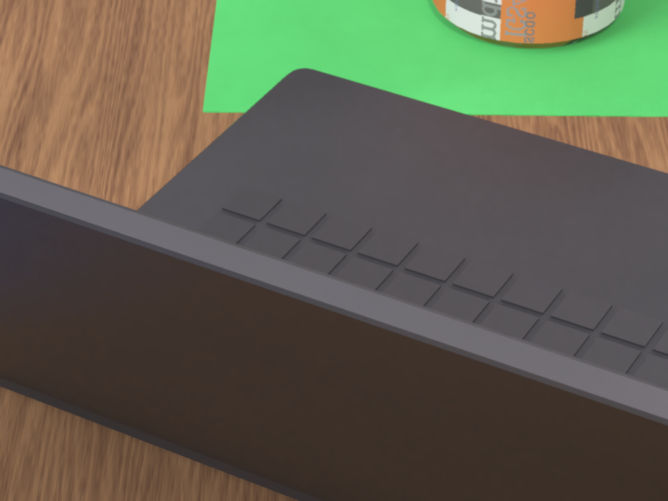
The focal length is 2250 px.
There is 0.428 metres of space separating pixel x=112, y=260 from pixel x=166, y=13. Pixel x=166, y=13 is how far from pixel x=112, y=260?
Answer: 0.428 metres.
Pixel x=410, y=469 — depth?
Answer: About 0.621 metres.
